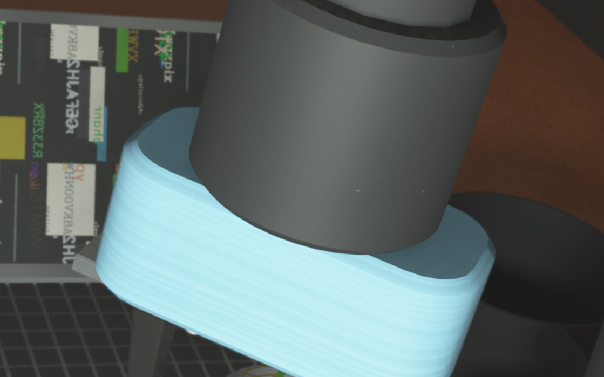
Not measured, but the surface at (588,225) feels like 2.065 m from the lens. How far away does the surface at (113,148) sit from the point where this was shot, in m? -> About 1.219 m.
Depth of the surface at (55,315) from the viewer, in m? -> The surface at (55,315) sits about 1.165 m away.
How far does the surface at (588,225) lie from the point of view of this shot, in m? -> Roughly 1.275 m.
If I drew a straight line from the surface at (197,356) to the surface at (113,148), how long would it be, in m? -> approx 0.165 m
